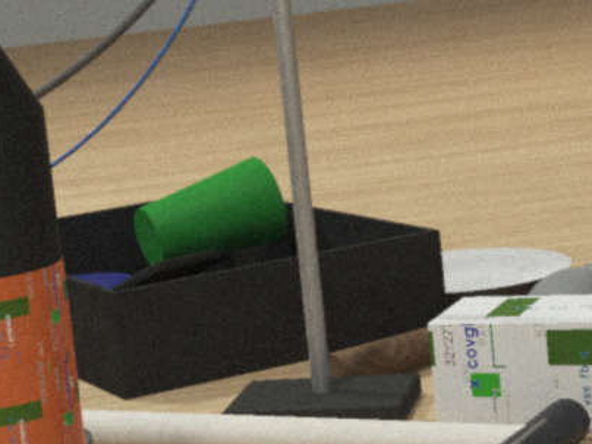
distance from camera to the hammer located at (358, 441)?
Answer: about 1115mm
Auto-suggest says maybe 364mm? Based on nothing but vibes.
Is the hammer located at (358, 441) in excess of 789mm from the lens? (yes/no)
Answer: yes
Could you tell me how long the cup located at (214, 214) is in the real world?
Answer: about 121mm
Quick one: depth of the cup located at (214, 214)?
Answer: about 1573mm
